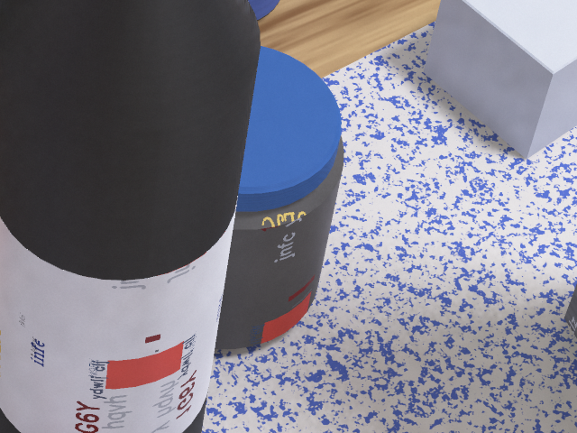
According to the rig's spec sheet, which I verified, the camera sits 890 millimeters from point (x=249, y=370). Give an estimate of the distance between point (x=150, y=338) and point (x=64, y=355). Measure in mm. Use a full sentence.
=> The direct distance between point (x=150, y=338) and point (x=64, y=355) works out to 33 millimeters.
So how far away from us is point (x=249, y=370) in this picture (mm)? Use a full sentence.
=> Measured from the camera, point (x=249, y=370) is 890 millimeters away.
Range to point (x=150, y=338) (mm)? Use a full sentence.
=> Point (x=150, y=338) is at a depth of 749 millimeters.
